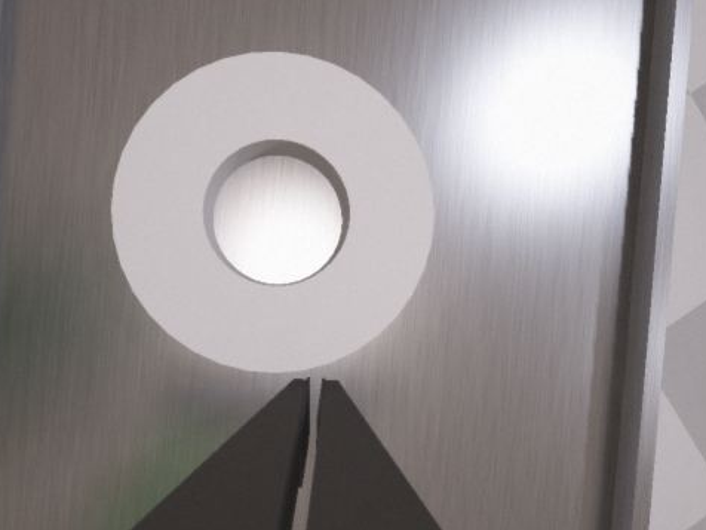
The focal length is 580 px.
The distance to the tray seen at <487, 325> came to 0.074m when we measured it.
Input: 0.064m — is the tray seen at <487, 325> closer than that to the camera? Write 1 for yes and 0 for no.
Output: 0
